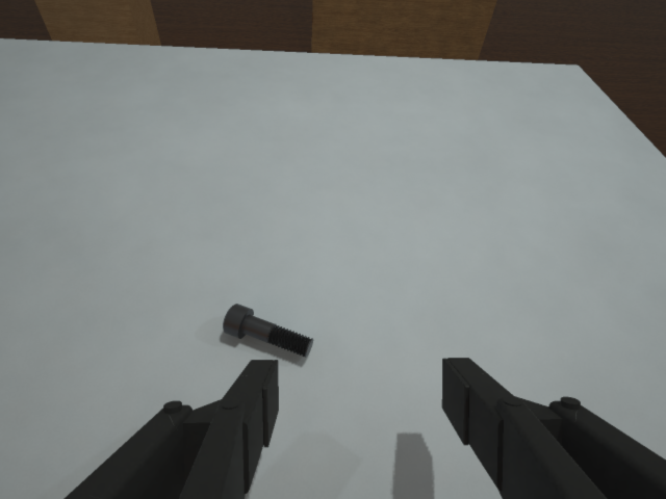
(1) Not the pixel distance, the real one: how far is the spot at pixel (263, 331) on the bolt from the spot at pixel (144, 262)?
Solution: about 8.9 centimeters
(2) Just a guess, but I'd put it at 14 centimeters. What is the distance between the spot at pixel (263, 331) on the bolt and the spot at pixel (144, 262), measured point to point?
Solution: about 8.9 centimeters
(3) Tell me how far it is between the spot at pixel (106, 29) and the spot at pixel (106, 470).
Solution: about 221.5 centimeters
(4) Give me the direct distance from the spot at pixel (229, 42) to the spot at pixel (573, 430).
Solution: about 270.5 centimeters
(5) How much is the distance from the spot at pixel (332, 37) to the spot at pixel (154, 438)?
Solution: about 214.5 centimeters
